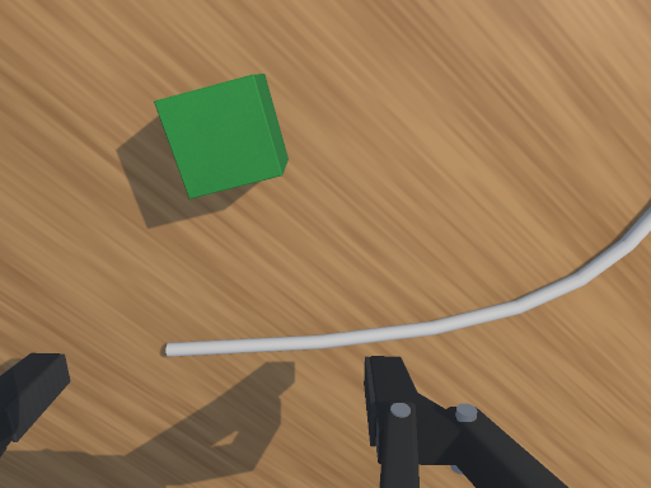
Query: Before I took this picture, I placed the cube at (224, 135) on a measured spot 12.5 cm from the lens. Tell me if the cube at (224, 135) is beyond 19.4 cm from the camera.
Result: No
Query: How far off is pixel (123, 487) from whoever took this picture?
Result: 20.3 cm from the camera.
